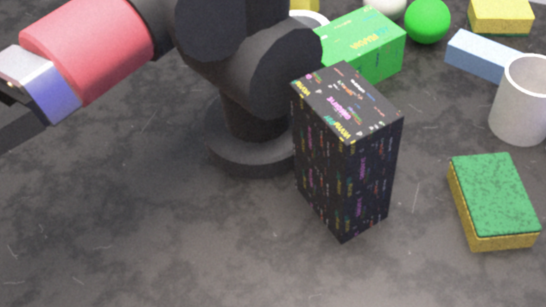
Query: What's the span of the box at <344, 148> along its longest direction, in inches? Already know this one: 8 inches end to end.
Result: 8
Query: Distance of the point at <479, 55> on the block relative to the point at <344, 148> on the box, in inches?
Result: 15
